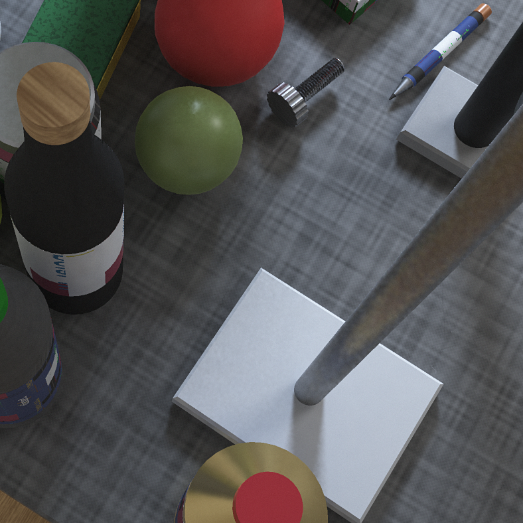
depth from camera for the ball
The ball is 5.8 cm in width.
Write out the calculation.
True size: about 5.8 cm (from the question)
Edges: (137, 123), (239, 157)
Size in pixels = sqrt((239 - 137)^2 + (157 - 123)^2) = 108 px
Focal length: about 1020 px
Depth = focal length * true size / size in pixels = 1020 * 5.8 / 108 = 54.8 cm
